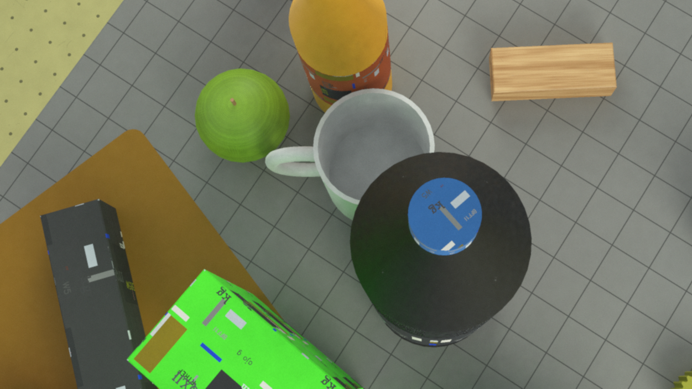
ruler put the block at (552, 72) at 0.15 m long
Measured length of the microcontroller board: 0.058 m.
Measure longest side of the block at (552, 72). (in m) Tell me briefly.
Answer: It's 0.15 m long.
